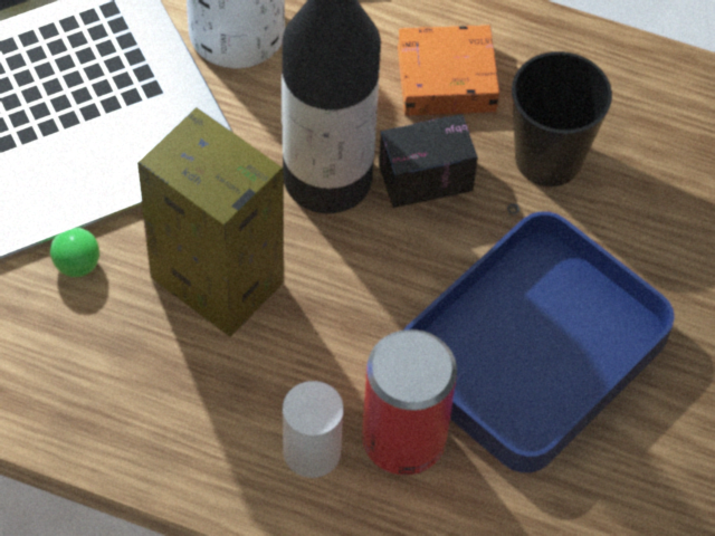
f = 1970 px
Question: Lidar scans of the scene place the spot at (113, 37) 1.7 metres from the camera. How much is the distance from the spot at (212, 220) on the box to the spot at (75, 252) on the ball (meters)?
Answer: I get 0.18 metres.

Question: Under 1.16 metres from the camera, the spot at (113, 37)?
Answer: No

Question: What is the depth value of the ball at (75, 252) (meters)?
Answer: That's 1.56 metres.

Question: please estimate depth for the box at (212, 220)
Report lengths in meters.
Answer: It's 1.43 metres away.

